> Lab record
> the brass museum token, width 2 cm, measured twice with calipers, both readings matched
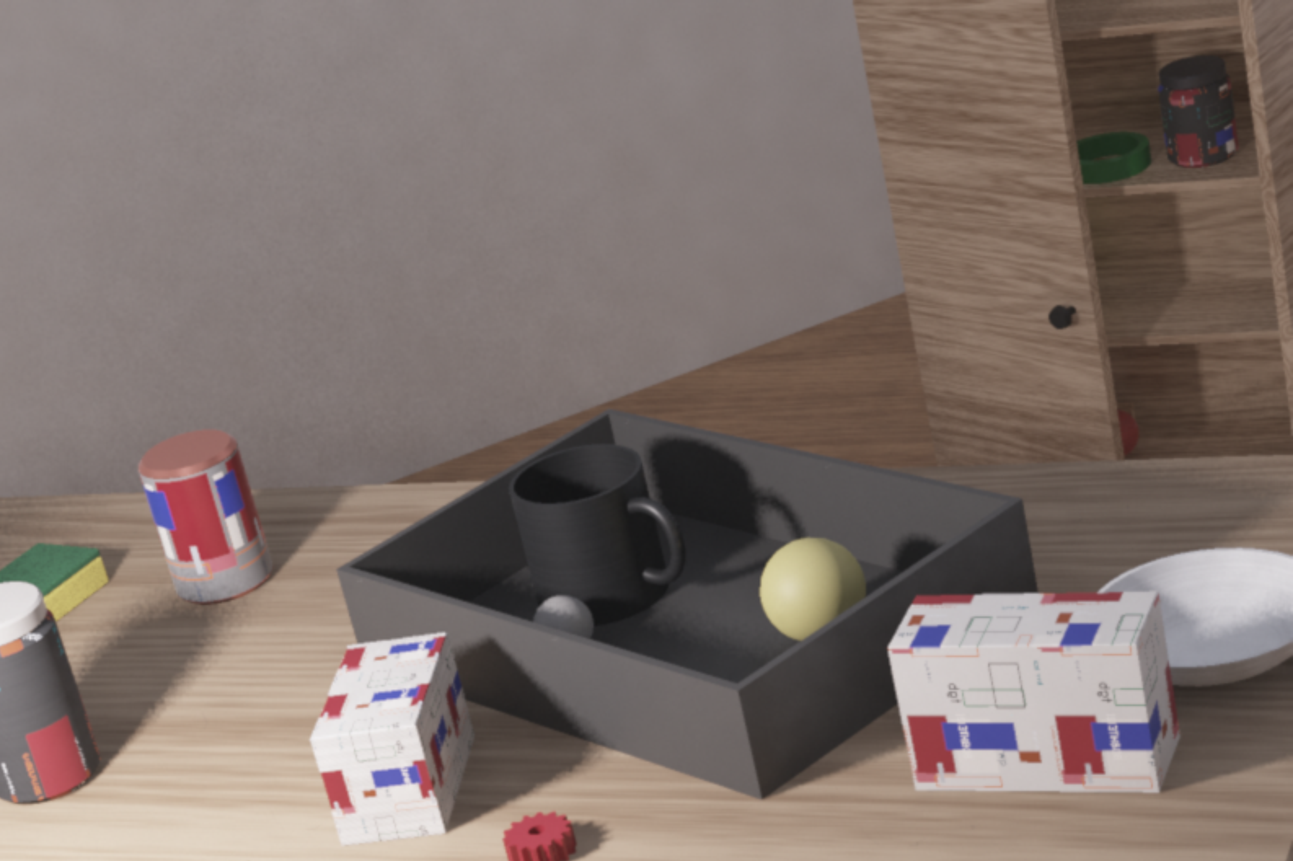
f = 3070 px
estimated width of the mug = 10 cm
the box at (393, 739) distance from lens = 184 cm
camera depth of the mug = 203 cm
